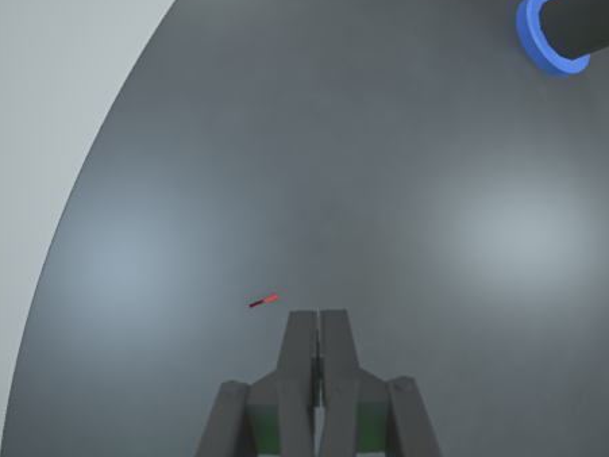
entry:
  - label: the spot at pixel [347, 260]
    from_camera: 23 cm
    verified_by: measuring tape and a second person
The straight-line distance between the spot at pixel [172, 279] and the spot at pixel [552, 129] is 27.4 cm.
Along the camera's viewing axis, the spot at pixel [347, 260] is 23 cm out.
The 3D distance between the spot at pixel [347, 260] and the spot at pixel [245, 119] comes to 9.7 cm.
